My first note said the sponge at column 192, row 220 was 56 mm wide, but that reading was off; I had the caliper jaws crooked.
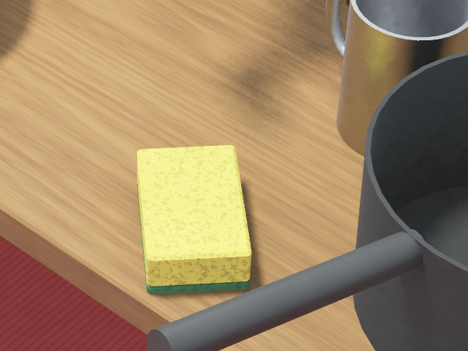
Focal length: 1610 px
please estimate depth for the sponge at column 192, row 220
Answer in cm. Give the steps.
Physical span ≈ 6.5 cm
Endpoints: (140, 223), (245, 214)
Span in the image = √((245 − 140)² + (223 − 214)²) = 105 px
Depth = focal length × physical span ÷ span in the image = 1610 × 6.5 ÷ 105 = 99.7 cm
